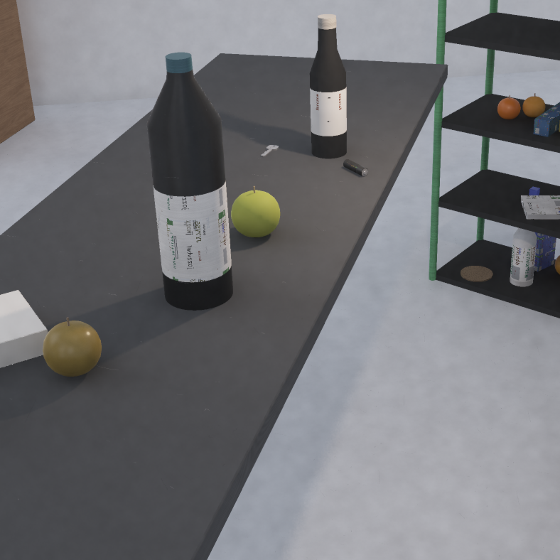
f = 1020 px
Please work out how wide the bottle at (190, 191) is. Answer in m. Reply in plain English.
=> The physical width of the bottle at (190, 191) comes out to 0.09 m.
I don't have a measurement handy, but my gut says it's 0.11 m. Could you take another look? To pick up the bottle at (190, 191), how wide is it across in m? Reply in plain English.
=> The span of the bottle at (190, 191) from edge to edge is 0.09 m.
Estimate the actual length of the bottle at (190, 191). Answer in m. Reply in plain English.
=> The longest visible dimension of the bottle at (190, 191) is 0.32 m.
